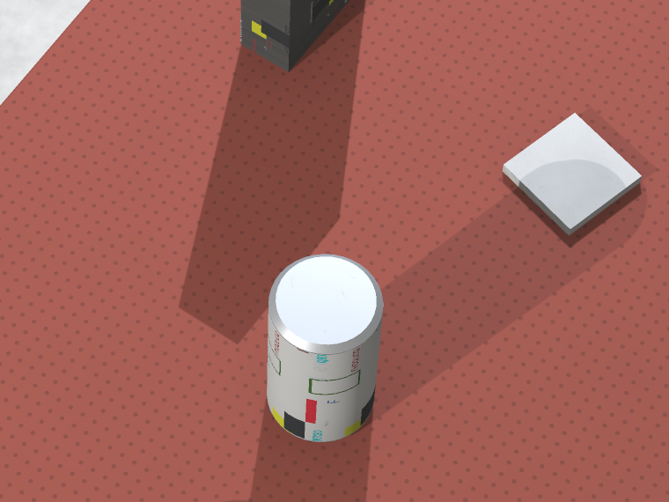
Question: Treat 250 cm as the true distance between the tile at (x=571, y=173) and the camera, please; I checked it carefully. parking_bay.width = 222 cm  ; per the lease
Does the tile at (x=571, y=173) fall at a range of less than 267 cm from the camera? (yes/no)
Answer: Yes.

